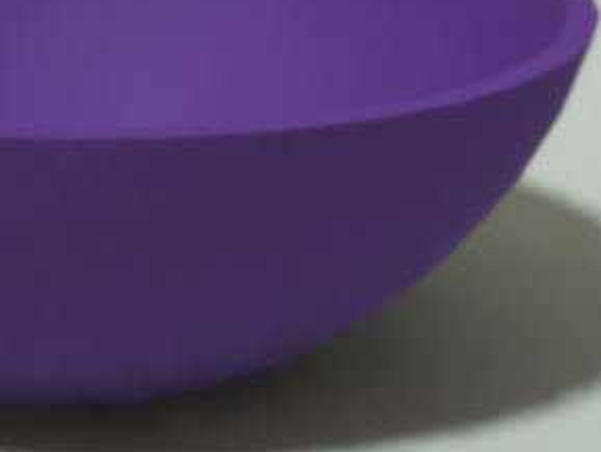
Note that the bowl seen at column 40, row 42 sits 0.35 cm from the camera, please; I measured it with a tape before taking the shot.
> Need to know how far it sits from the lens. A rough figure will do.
I think there's been a mix-up: it looks like 0.35 meters, not 0.35 cm.
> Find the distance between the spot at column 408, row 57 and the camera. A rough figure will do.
0.33 meters
